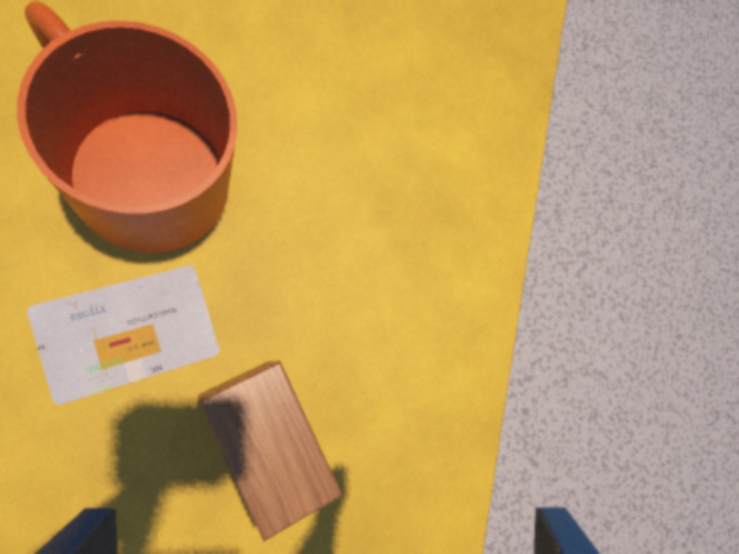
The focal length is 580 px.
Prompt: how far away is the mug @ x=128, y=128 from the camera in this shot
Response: approximately 337 millimetres

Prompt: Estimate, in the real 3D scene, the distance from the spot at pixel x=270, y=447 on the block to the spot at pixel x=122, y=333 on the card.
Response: approximately 110 millimetres

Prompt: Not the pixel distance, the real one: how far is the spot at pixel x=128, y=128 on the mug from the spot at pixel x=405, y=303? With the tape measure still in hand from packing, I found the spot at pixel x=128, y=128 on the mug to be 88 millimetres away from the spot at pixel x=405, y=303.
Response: 88 millimetres

